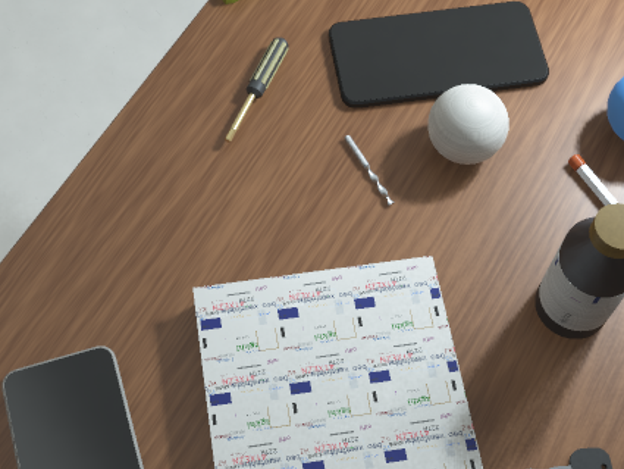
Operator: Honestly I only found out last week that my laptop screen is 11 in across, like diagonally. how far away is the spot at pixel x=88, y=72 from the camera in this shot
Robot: ~69.8 in
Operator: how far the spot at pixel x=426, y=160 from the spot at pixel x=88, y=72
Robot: ~43.1 in
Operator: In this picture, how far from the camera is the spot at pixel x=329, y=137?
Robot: ~31.7 in
